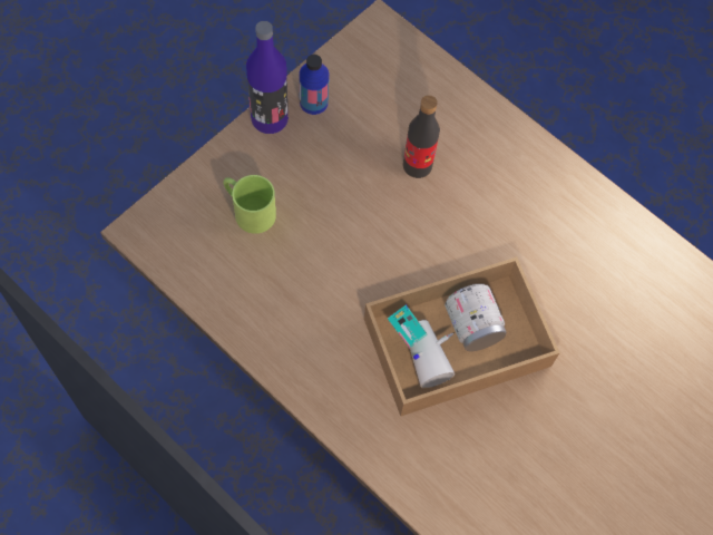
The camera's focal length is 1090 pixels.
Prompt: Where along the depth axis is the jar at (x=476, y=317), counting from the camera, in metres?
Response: about 2 m

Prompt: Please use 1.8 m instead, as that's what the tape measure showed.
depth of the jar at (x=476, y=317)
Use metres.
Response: 1.8 m

